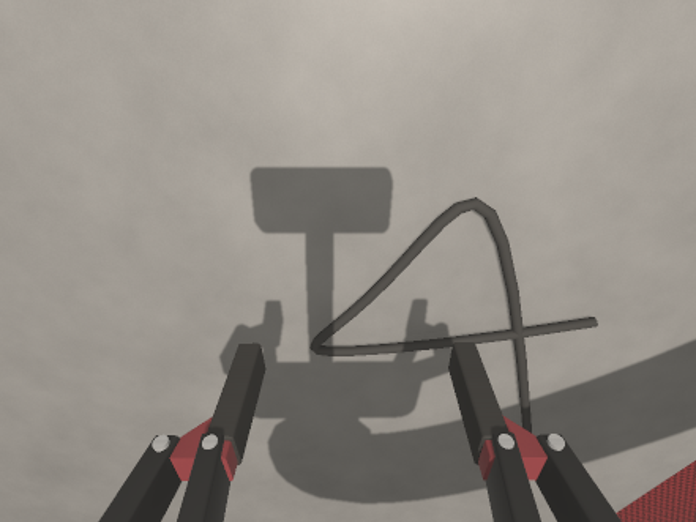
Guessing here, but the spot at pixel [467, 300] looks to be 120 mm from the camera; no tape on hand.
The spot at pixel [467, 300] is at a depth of 223 mm.
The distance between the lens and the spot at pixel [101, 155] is 180 mm.
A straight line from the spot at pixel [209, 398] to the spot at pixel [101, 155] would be 177 mm long.
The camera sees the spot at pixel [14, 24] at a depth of 153 mm.
